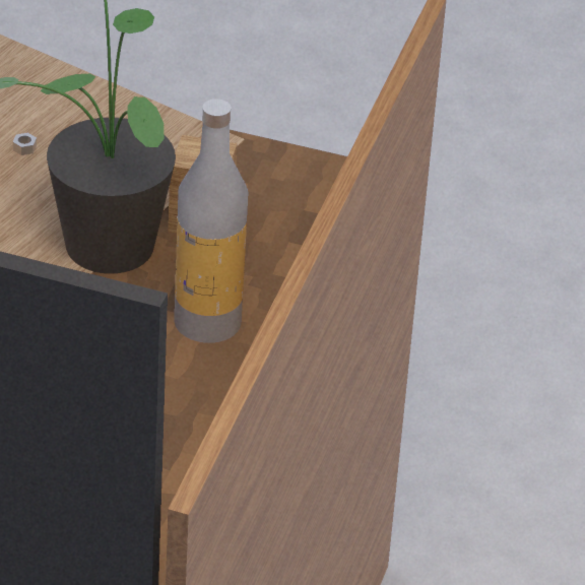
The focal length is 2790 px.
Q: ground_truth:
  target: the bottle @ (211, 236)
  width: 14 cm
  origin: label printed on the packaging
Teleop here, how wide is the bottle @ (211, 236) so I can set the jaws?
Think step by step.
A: Real size ≈ 14.0 cm (from the question)
Answer: 14.0 cm
